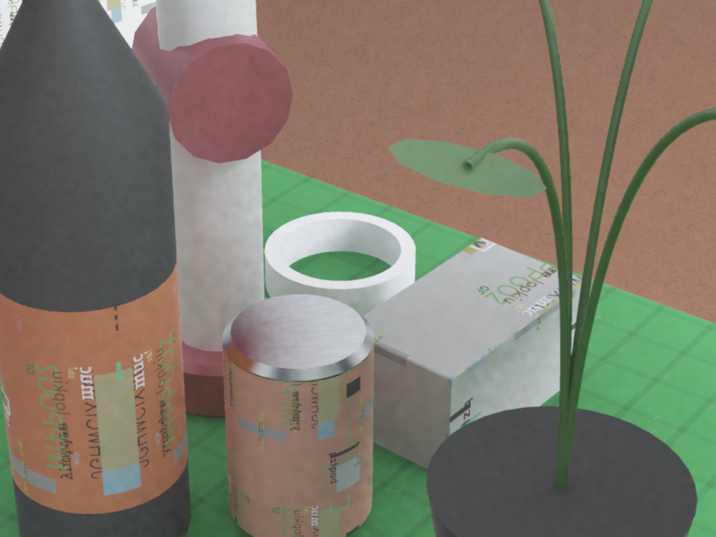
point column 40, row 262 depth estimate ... 0.764m.
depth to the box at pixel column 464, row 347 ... 0.915m.
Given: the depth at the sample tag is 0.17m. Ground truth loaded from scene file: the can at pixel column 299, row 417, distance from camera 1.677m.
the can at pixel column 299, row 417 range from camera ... 1.677m.
